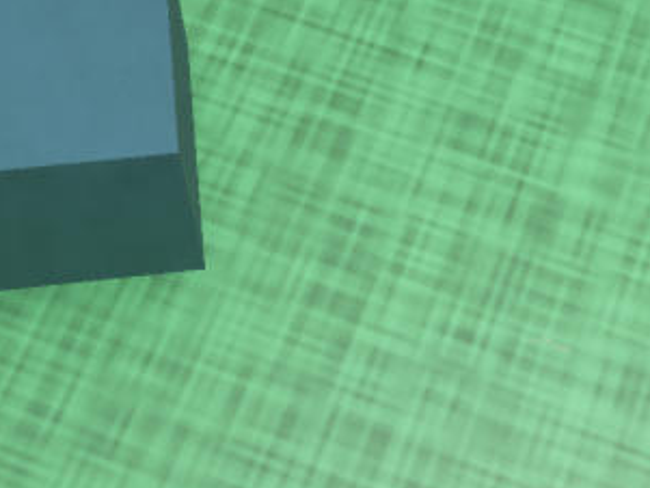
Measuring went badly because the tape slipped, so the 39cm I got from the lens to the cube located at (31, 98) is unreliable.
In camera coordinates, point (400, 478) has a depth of 16.7cm.
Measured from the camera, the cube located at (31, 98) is 15cm away.
